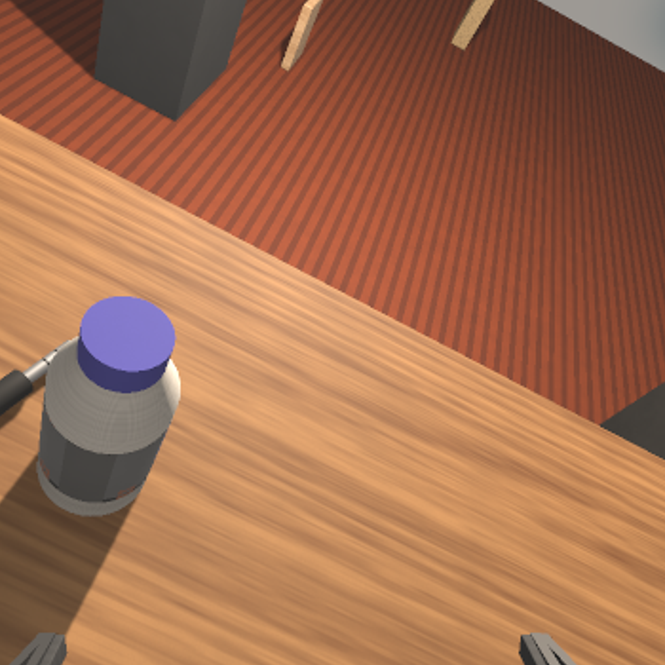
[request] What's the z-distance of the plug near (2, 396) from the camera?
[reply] 250 mm
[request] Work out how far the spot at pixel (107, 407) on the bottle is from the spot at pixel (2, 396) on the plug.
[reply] 88 mm
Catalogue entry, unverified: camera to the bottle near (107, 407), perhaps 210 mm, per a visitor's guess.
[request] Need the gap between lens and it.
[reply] 194 mm
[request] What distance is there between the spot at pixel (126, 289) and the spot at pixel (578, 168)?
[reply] 2669 mm
